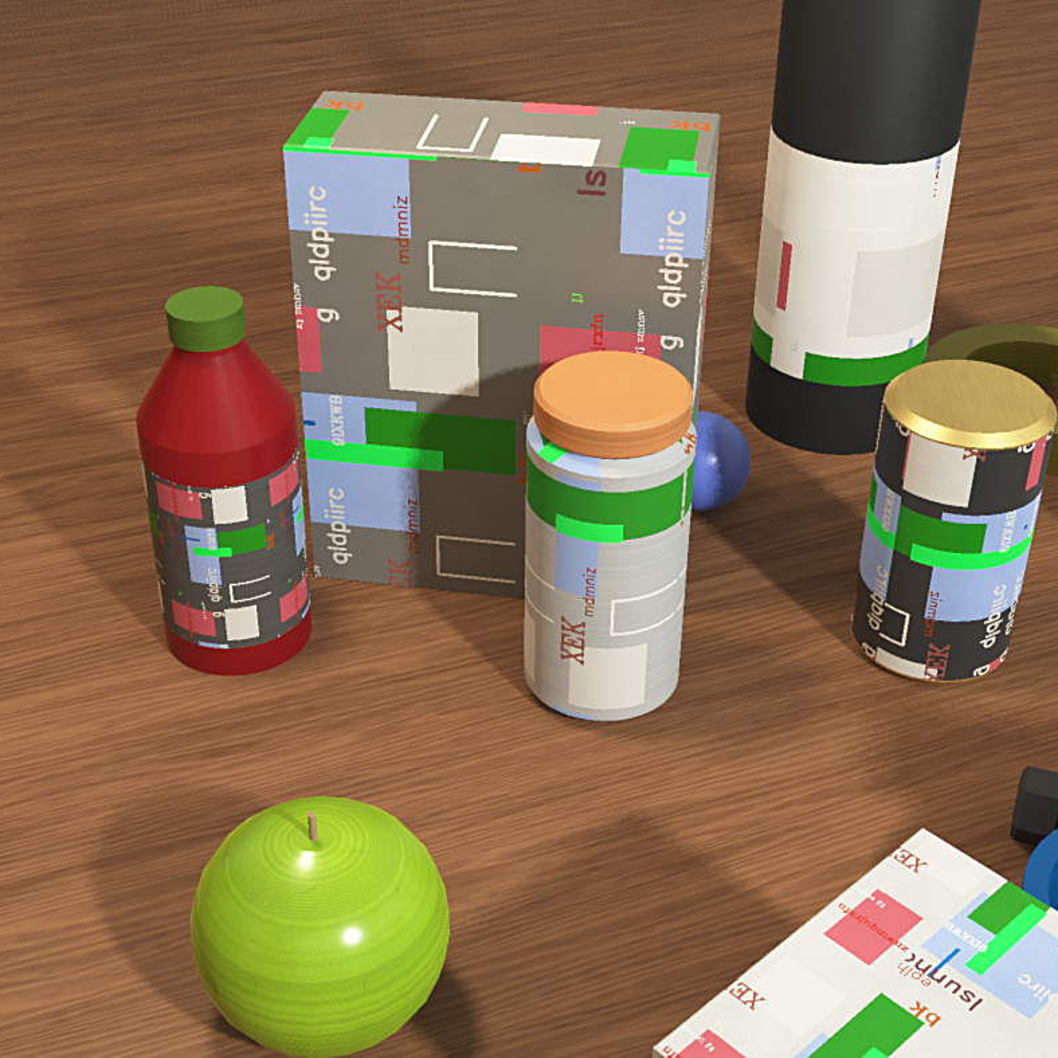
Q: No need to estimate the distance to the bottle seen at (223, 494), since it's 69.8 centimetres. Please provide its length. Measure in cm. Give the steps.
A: Depth ≈ 69.8 cm (your figure)
Edges: (202, 286), (241, 674)
Apparent size = √((241 − 202)² + (674 − 286)²) = 390 px
Focal length ≈ 1720 px
Physical size = depth × apparent size ÷ focal length = 69.8 × 390 ÷ 1720 = 15.8 cm
